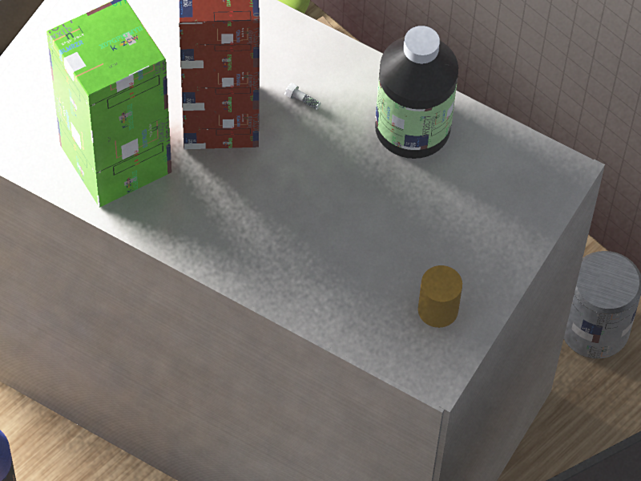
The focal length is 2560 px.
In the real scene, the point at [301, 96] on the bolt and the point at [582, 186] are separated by 0.26 m, point to point.
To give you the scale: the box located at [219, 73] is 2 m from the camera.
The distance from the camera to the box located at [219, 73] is 2 m.
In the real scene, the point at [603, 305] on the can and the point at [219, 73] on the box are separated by 0.56 m, point to point.
